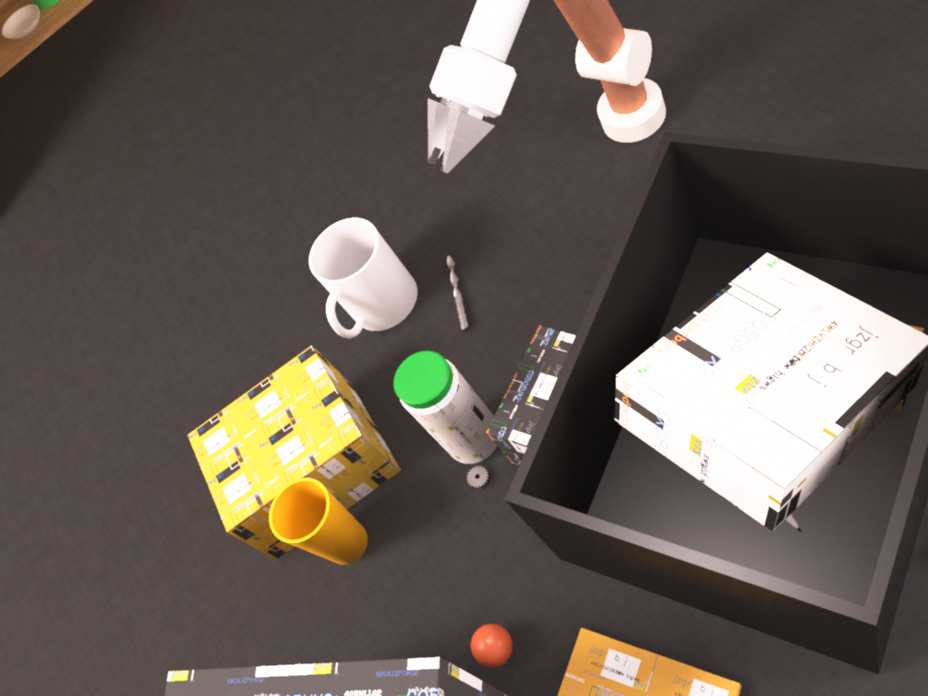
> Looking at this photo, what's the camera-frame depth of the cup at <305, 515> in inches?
40.1
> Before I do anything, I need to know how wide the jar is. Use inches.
2.4
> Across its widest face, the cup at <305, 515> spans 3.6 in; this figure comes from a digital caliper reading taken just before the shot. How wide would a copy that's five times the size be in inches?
18
